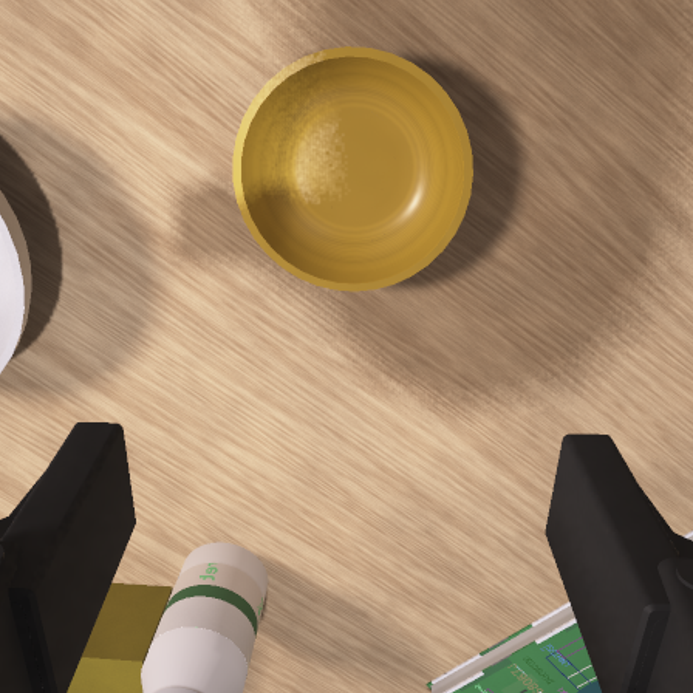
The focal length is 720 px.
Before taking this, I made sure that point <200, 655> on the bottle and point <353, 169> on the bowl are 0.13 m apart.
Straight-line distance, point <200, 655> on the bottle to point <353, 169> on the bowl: 0.13 m.
